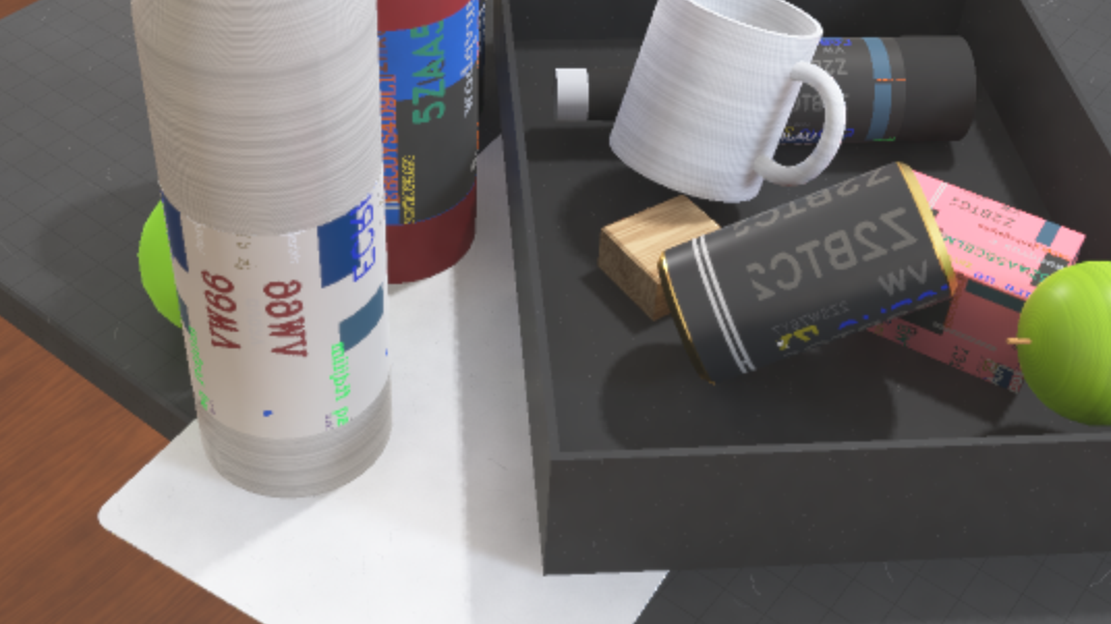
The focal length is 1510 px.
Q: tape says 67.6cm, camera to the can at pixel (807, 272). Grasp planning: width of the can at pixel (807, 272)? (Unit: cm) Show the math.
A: Depth ~ 67.6 cm (from the question)
Opposite edges: (780, 207), (831, 340)
Span in the image = sqrt((831 - 780)**2 + (340 - 207)**2) = 142 px
Actual span = depth * span in the image / focal length = 67.6 * 142 / 1510 = 6.4 cm
